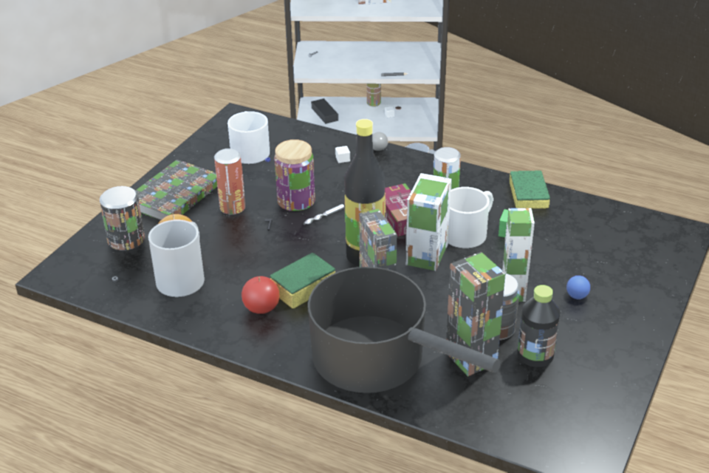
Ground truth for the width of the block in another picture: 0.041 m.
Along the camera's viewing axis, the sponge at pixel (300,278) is 1.9 m out.
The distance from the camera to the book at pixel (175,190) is 2.2 m.
